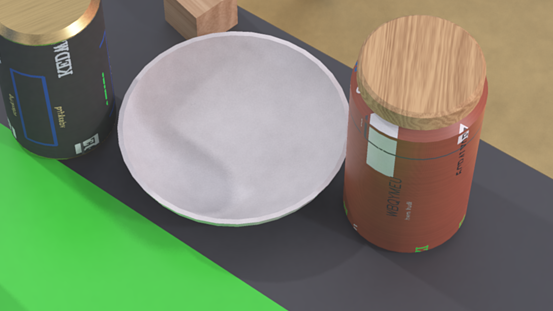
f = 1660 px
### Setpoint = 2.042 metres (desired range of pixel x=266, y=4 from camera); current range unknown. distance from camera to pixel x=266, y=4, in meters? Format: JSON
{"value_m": 1.97}

